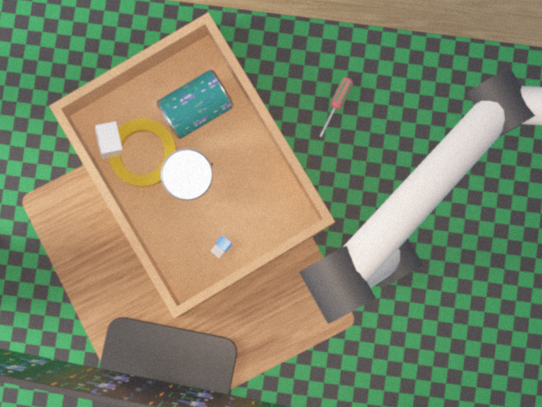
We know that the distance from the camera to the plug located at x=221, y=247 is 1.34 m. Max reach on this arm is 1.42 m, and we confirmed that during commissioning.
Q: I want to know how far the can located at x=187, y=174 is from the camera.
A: 1.3 m
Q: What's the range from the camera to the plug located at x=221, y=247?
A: 1.34 m
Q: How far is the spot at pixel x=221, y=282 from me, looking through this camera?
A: 1.29 m
